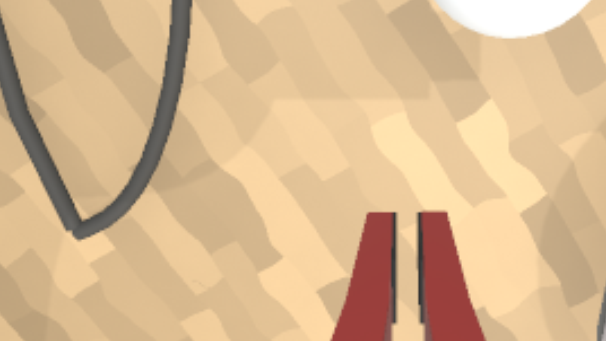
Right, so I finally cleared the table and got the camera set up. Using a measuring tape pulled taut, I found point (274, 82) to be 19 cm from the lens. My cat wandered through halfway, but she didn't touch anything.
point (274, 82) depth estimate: 19 cm
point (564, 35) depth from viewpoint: 17.4 cm
